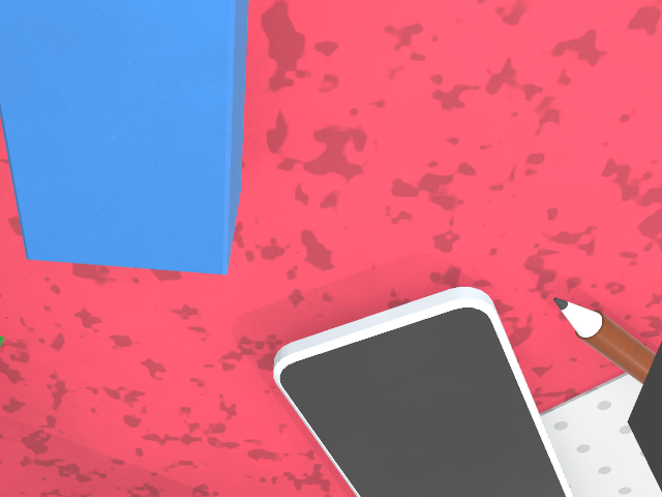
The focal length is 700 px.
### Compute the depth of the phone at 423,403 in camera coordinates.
218 millimetres.

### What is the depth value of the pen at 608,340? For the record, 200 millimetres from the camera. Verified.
200 millimetres.

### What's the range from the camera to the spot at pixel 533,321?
209 millimetres.

